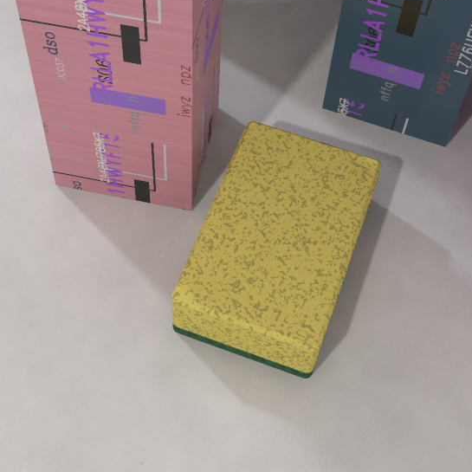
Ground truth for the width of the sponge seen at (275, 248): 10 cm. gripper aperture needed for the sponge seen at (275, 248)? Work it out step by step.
Actual span = 10.0 cm (given)
There's nothing to calculate: the width is 10.0 cm.
